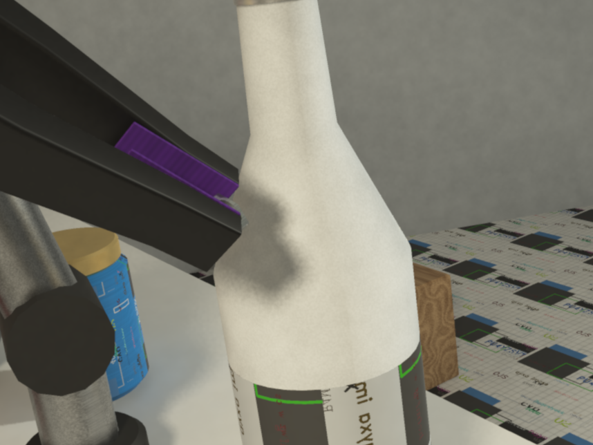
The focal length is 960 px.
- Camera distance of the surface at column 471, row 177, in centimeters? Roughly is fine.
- 328 cm
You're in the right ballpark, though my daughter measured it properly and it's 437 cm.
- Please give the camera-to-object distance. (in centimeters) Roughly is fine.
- 437 cm
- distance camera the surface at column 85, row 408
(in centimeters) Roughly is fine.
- 71 cm
